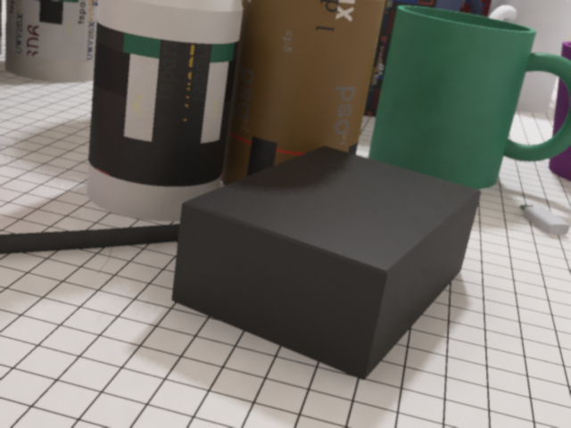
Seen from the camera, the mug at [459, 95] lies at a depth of 40 cm.
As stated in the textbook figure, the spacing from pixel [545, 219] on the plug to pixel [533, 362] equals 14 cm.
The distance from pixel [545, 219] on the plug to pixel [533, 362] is 14 cm.
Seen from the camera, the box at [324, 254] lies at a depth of 22 cm.
